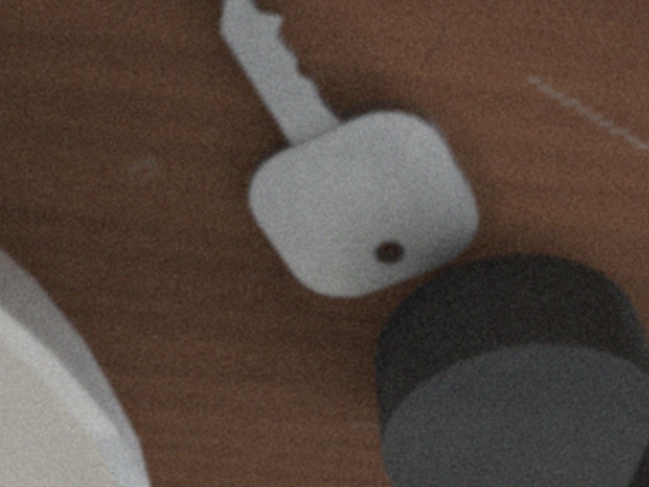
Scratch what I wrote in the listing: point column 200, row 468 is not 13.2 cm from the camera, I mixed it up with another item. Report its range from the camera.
roughly 16.1 cm
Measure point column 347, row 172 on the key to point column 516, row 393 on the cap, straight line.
roughly 3.5 cm
